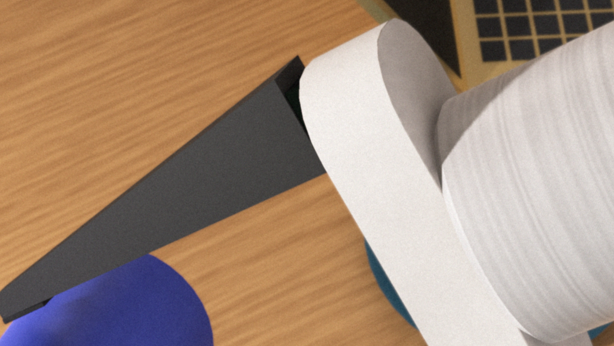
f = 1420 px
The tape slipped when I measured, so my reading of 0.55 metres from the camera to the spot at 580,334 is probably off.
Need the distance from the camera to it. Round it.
The range from the camera to the spot at 580,334 is 0.41 metres.
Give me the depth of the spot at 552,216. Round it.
The z-distance from the camera to the spot at 552,216 is 0.34 metres.
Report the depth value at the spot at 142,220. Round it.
The spot at 142,220 is at a depth of 0.41 metres.
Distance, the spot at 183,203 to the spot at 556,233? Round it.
The segment joining the spot at 183,203 and the spot at 556,233 has a length of 0.11 metres.
